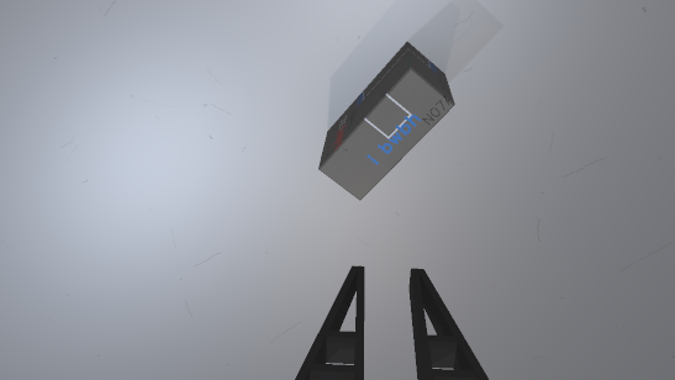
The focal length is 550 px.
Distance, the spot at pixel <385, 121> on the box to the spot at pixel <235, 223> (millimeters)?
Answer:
around 148mm
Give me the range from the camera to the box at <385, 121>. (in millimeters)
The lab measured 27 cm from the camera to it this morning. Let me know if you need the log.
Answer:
270mm
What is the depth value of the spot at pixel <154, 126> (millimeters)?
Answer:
around 339mm
